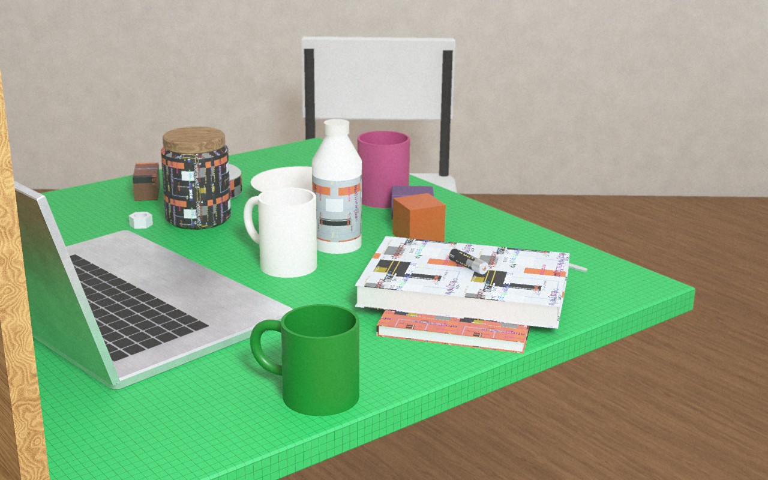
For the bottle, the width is 0.06 m.
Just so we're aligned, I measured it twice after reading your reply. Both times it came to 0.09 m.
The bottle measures 0.09 m across.
